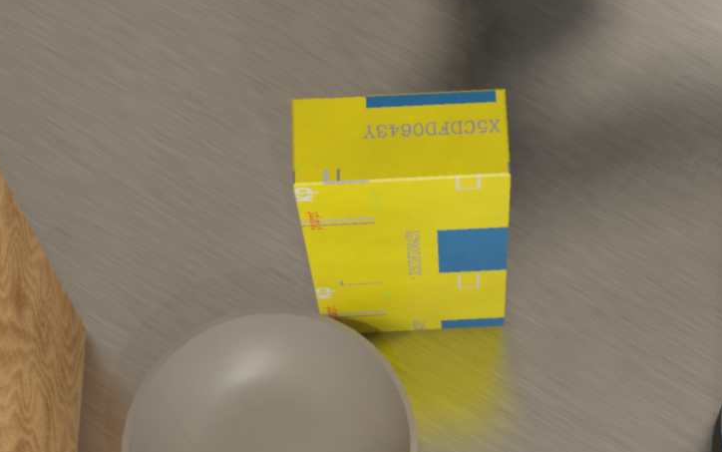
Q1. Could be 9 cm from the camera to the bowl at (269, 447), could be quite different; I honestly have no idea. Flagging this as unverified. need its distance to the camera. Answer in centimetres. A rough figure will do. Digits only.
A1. 93

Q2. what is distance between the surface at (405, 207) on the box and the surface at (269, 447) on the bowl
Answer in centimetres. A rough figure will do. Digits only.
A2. 17

